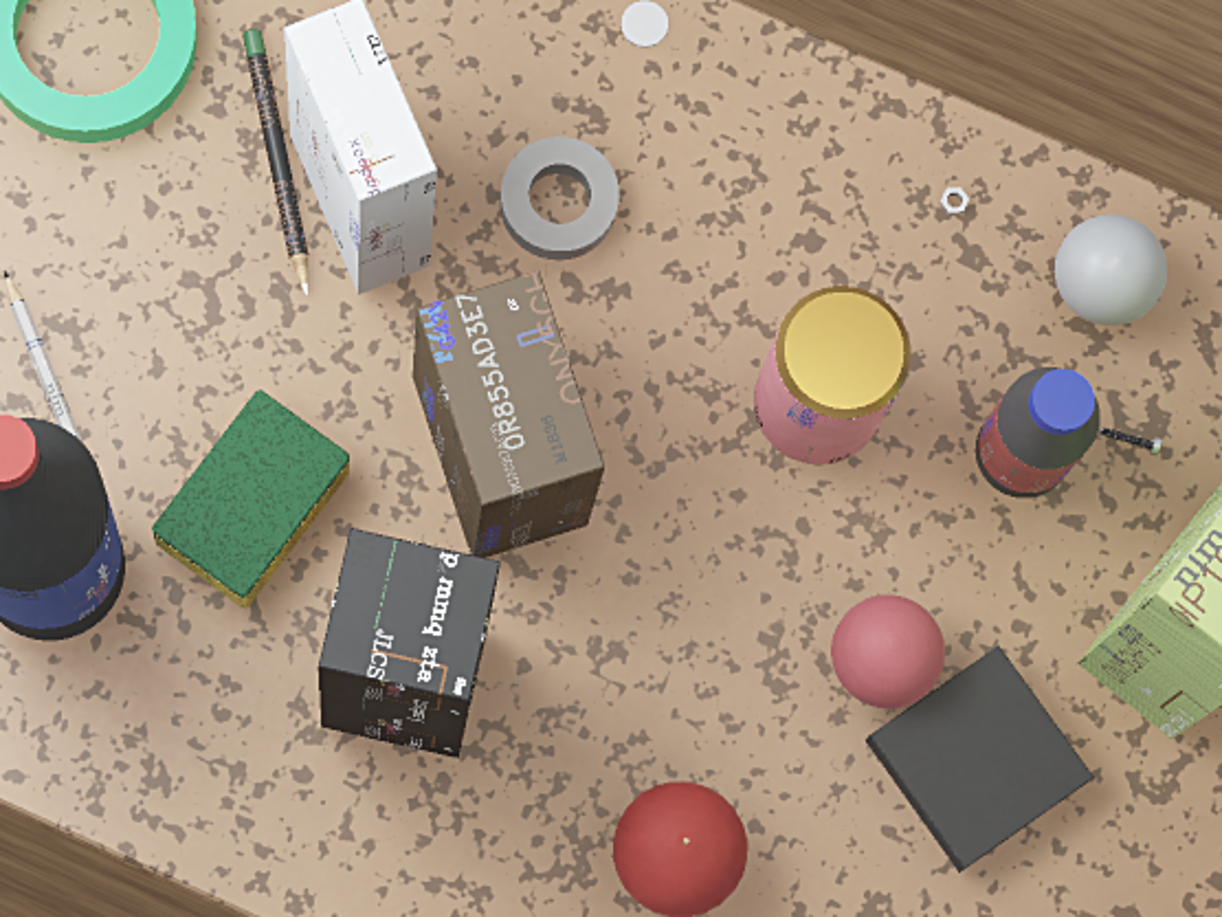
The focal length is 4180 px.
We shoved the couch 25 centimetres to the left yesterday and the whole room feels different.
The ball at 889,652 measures 6 centimetres across.
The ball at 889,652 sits 206 centimetres from the camera.
